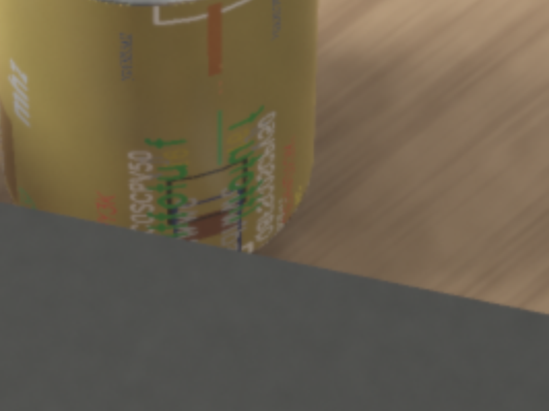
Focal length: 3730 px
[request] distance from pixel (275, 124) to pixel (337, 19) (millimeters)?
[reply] 85
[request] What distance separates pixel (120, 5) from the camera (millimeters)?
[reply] 782
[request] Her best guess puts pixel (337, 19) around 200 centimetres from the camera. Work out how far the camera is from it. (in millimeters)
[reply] 914
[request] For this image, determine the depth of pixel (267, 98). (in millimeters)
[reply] 824
